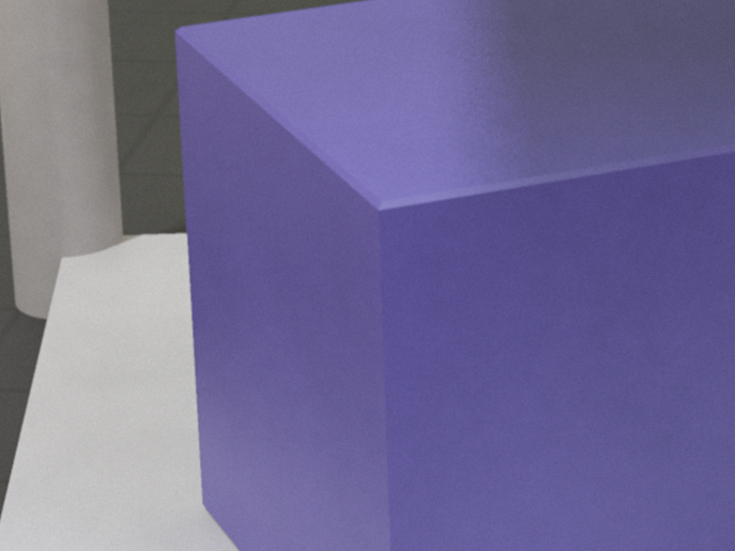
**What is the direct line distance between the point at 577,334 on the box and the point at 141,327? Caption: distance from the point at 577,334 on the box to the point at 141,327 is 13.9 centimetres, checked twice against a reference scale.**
13.9 centimetres

